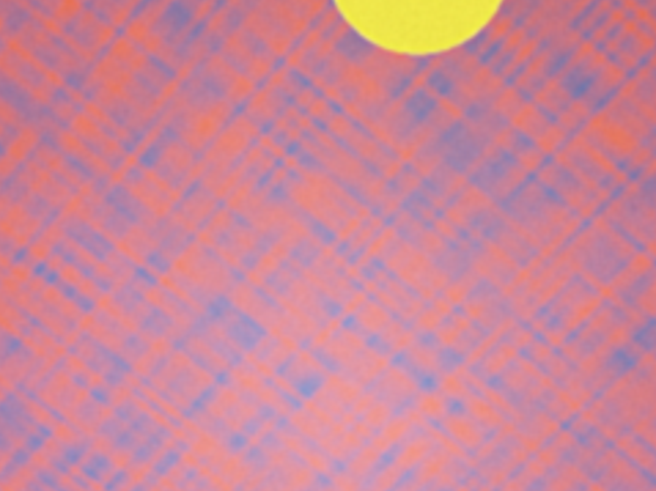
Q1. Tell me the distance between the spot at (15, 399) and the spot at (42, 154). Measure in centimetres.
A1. Around 8.9 centimeters

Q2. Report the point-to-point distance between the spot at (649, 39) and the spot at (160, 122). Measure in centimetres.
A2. Around 15.1 centimeters

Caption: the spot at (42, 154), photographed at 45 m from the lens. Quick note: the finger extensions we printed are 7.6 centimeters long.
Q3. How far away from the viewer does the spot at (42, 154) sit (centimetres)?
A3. About 45 centimeters, going by the photo. Is 45 m a typo?

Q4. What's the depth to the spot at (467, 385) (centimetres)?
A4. Around 46.7 centimeters

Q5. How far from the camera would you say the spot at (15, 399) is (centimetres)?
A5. Around 48.3 centimeters

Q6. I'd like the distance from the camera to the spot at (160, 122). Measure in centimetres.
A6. Around 44.2 centimeters

